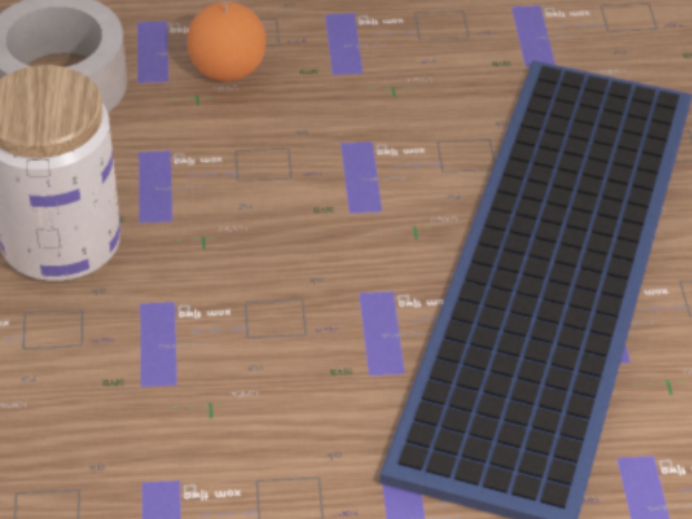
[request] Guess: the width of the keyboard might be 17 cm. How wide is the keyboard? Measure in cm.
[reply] 12.7 cm
